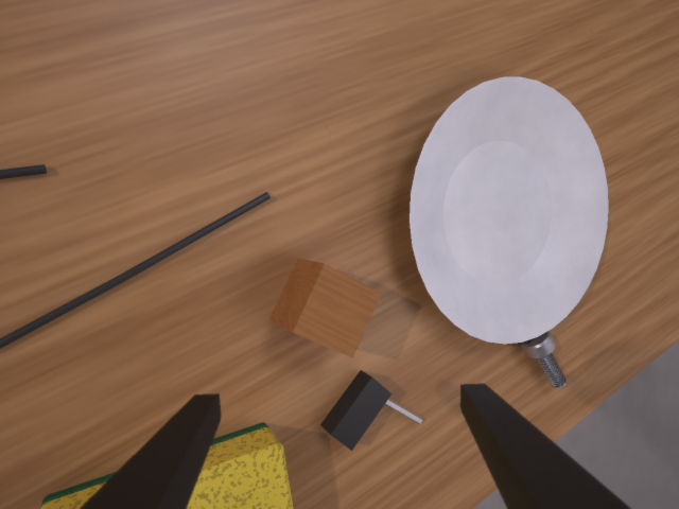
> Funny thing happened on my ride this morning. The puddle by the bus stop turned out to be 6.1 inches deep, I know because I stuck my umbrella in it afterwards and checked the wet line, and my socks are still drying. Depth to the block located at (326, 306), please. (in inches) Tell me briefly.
Approximately 9.8 inches.
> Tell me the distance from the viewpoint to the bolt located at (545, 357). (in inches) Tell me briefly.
13.9 inches from the camera.
